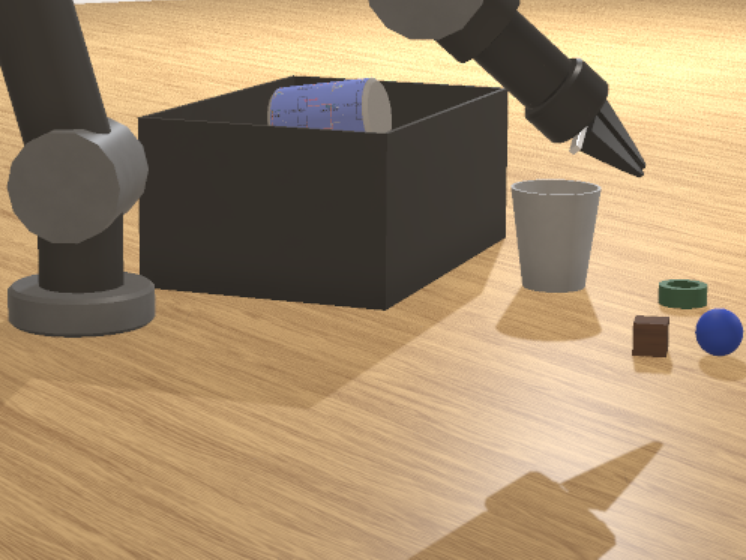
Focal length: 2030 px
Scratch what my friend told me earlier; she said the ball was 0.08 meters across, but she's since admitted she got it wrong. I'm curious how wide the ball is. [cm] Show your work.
Distance from the camera ≈ 177.3 cm
Opposite edges: (695, 331), (742, 331)
Size in pixels = 742 - 695 = 47 px
Physical size = distance from the camera · size in pixels / focal length = 177.3 · 47 / 2030 = 4.1 cm
